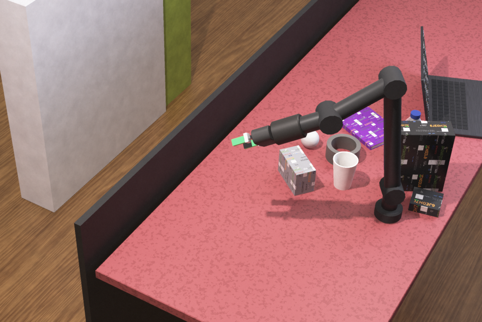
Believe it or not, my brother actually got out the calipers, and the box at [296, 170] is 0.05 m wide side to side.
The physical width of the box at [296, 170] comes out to 0.05 m.
